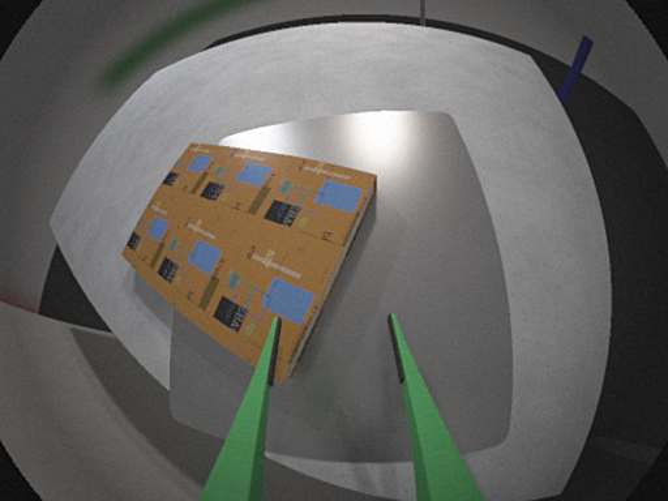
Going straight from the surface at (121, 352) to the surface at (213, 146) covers 99.7 centimeters.
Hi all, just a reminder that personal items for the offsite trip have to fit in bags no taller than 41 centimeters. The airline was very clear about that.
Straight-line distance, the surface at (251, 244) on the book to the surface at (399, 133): 17.3 centimeters.
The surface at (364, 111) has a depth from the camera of 23.2 centimeters.
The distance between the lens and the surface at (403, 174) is 19.2 centimeters.
